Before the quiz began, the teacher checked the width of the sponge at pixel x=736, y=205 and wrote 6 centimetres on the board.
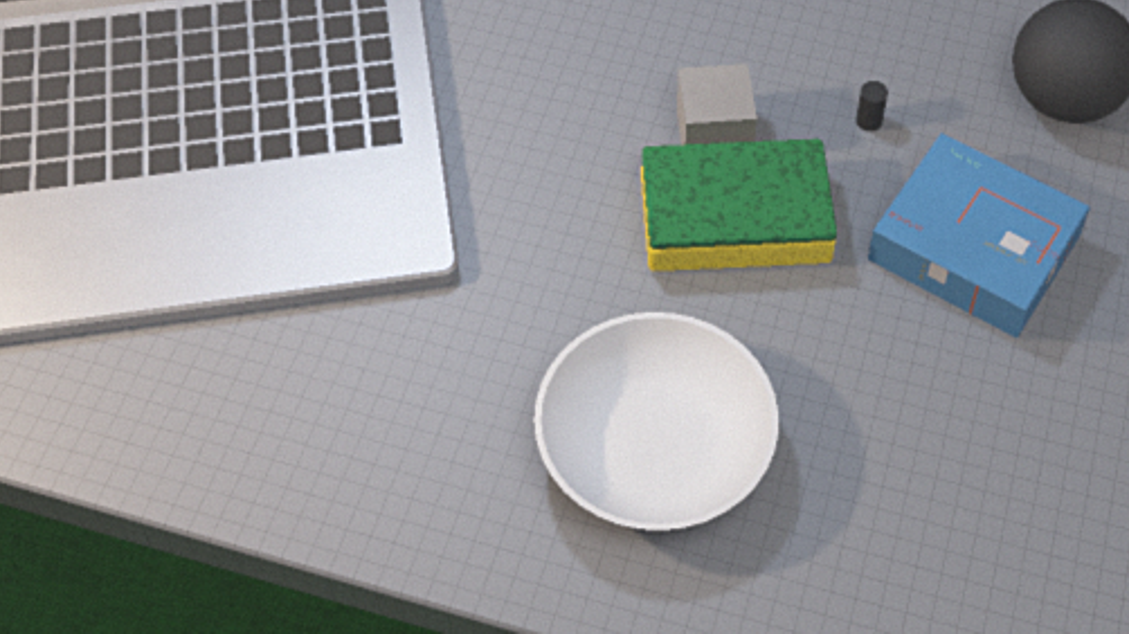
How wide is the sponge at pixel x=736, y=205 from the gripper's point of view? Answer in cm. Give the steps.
Physical span ~ 6.0 cm (from the question)
So the width is 6.0 cm.
